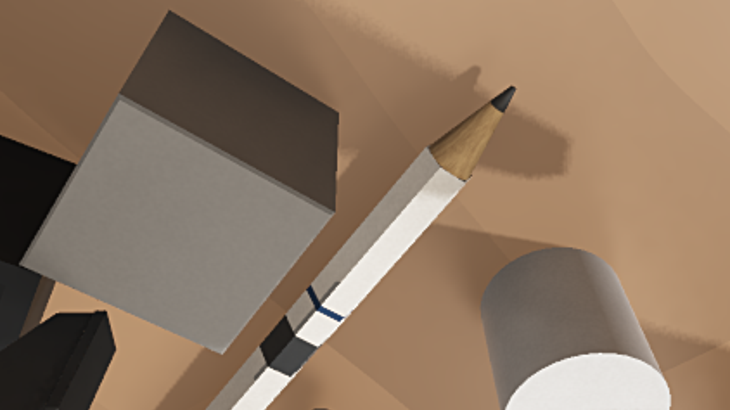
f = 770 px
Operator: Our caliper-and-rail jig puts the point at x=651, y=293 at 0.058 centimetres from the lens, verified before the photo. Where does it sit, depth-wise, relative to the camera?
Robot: That 0.058 centimetres doesn't fit this picture. I'd estimate 16.3 centimetres.
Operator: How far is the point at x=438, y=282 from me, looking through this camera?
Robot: The camera is 16 centimetres from the point at x=438, y=282.
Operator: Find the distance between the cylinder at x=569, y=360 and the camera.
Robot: The camera is 13.1 centimetres from the cylinder at x=569, y=360.
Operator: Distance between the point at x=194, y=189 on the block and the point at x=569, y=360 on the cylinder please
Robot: Somewhere around 6.9 centimetres.
